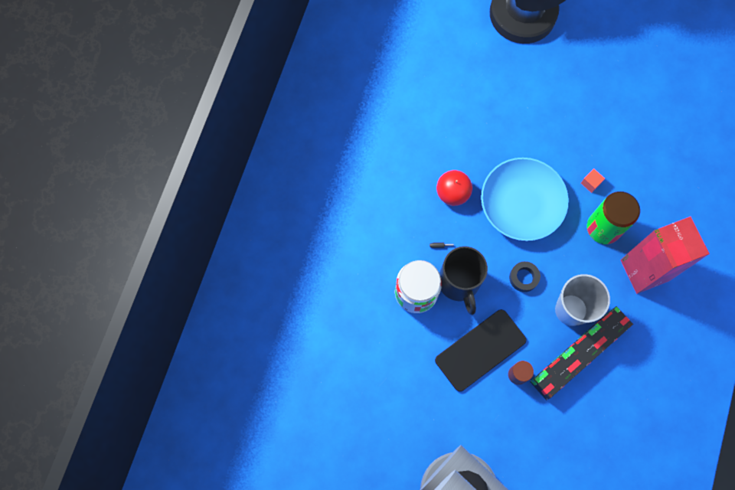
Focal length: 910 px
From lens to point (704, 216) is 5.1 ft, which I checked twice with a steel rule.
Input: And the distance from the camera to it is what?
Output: 5.1 ft, going by the figure you gave.
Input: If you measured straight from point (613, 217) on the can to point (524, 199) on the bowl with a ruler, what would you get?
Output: It comes to 0.6 ft.
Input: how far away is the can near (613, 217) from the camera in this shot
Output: 4.7 ft.
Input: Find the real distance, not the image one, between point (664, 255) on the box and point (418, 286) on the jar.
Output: Straight line: 1.2 ft.
